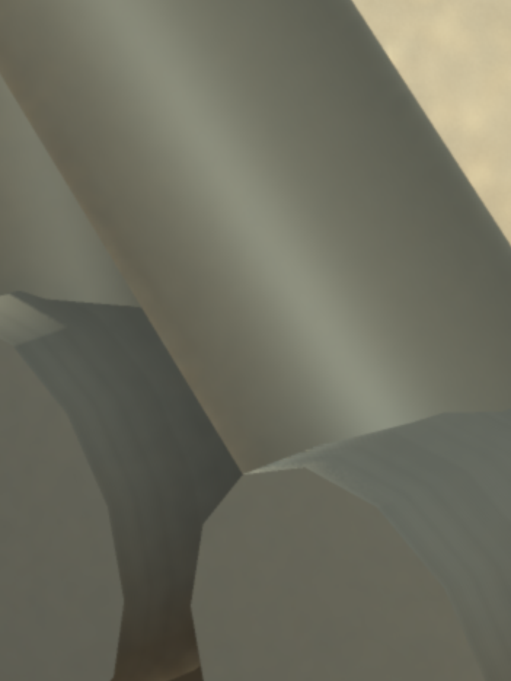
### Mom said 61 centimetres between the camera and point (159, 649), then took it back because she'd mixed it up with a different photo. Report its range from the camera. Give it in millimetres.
776

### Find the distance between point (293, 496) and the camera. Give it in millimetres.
692

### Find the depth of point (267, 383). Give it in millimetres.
718

